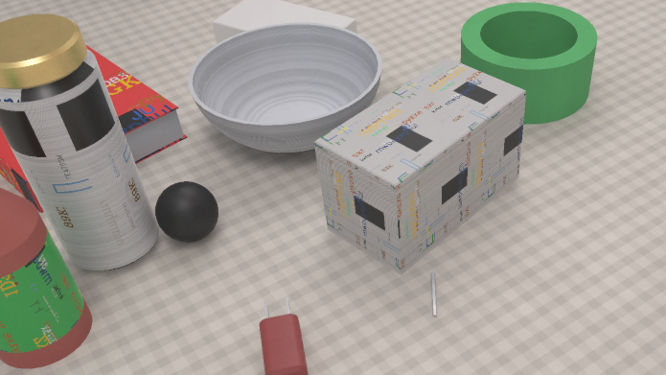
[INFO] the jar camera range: 404 millimetres
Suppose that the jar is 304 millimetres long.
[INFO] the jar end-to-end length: 304 millimetres
